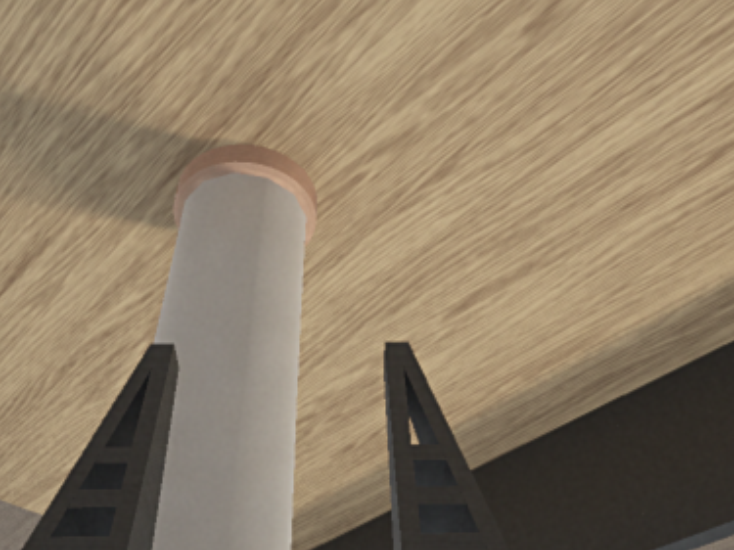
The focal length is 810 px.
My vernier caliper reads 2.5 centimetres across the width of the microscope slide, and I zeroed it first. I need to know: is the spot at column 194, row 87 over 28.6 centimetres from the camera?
Yes.
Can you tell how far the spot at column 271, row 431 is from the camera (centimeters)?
36.6 centimetres.
